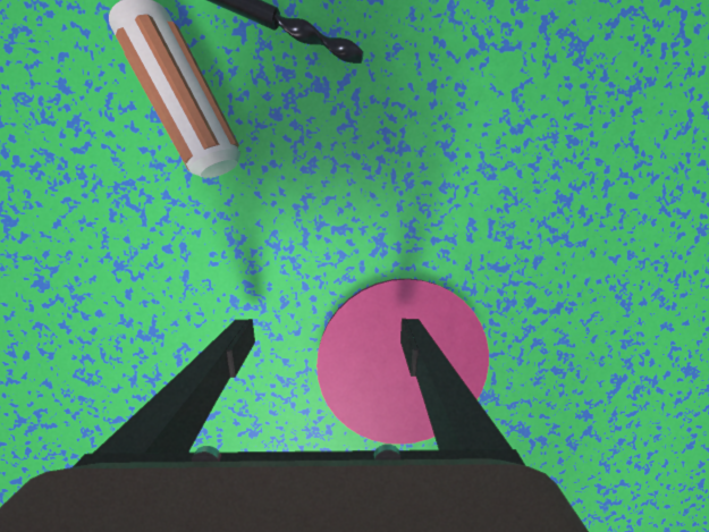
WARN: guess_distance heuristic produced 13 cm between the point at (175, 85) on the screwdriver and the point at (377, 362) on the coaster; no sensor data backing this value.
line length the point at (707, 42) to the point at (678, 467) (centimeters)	22.7
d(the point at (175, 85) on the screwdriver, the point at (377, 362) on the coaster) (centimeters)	14.5
